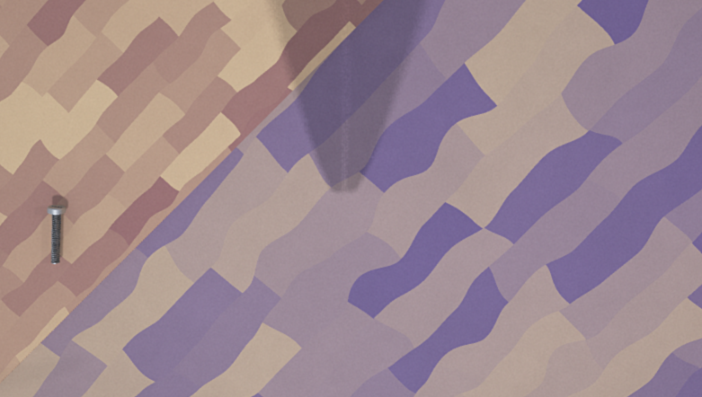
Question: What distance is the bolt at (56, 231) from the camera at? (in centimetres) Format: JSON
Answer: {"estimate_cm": 17.6}

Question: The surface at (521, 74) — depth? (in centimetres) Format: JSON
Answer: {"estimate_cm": 16.6}

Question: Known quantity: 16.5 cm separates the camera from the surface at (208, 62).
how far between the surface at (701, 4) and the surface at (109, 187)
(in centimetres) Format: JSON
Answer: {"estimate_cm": 21.6}

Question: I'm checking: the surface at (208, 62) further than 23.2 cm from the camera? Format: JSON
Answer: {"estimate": false}

